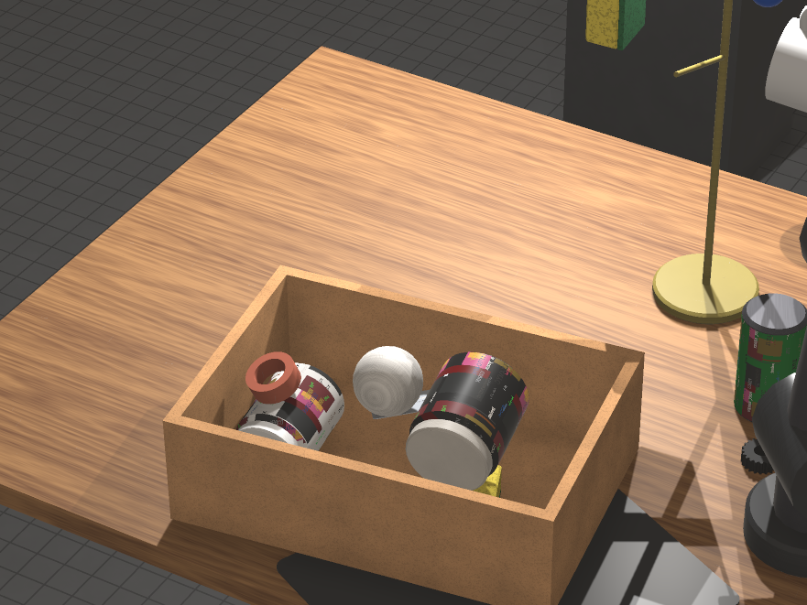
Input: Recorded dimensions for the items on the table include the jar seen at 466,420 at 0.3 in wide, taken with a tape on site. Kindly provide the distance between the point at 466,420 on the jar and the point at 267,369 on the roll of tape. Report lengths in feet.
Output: 0.8 ft
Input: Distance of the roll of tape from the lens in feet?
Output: 8.2 ft
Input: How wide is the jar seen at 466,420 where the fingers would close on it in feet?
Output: It looks closer to 0.3 ft, so I'd double-check that 0.3 in.
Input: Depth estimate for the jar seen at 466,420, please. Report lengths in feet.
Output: 7.8 ft
